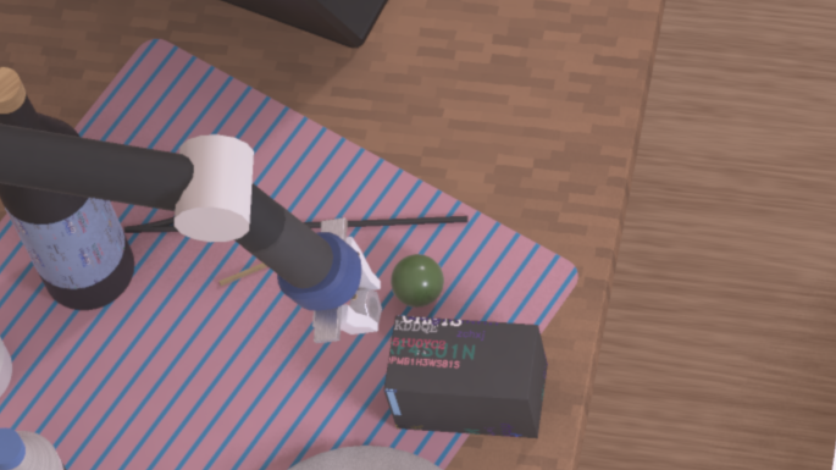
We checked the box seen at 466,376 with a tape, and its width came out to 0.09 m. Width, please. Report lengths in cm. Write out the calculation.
Actual size ≈ 9.0 cm (your figure)
There's nothing to calculate: the width is 9.0 cm.
